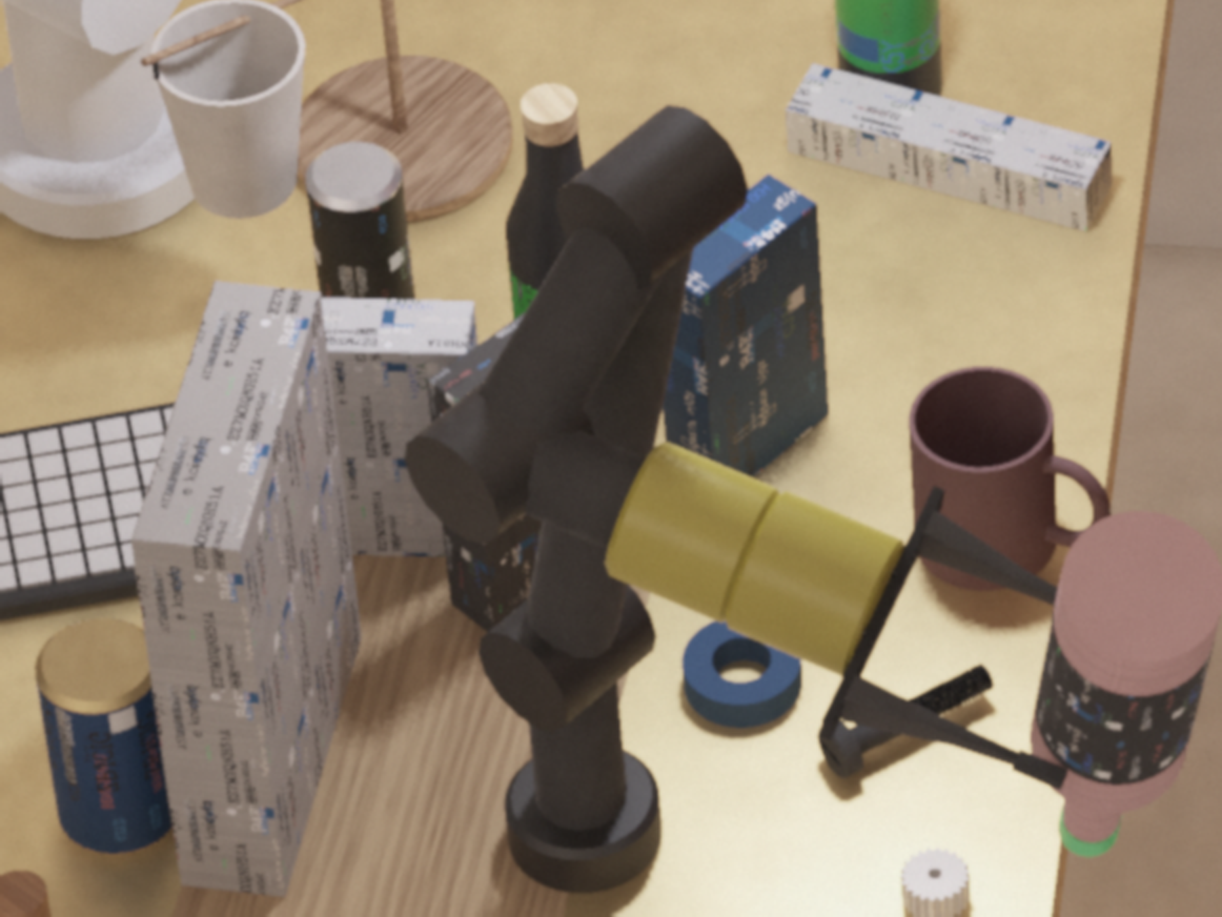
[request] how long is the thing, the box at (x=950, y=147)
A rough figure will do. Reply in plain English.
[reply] The span of the box at (x=950, y=147) along its longest direction is 0.2 m.
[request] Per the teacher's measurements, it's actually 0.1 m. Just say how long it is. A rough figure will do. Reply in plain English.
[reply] Along its longest axis, the box at (x=950, y=147) measures 0.1 m.
